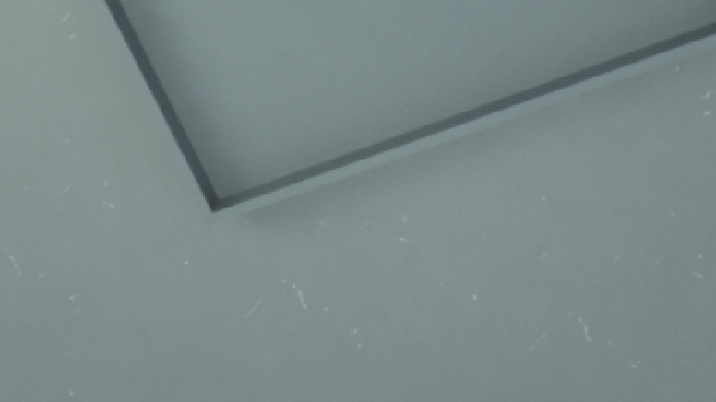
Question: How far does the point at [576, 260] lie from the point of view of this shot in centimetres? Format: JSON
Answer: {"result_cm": 45.7}

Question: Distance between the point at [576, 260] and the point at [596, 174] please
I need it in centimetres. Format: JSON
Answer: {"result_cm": 4.8}

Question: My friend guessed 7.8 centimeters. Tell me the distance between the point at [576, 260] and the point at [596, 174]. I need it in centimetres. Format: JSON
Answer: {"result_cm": 4.8}

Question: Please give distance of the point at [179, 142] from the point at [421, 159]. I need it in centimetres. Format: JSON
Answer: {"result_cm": 11.6}

